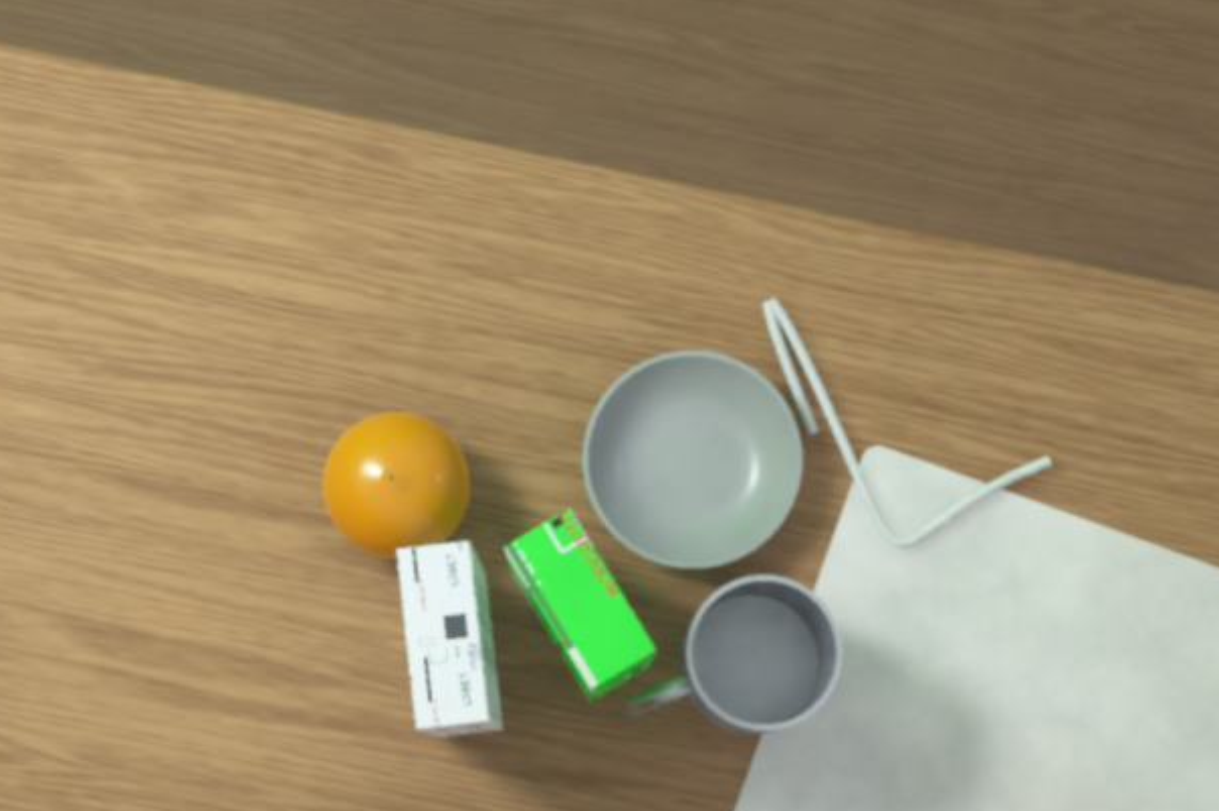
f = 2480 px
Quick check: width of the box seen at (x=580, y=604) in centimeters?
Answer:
4 centimetres.
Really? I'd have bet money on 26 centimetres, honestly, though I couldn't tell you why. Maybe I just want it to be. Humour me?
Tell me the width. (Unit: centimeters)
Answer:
4 centimetres.
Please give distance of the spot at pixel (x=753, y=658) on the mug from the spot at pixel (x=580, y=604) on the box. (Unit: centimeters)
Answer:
20 centimetres.
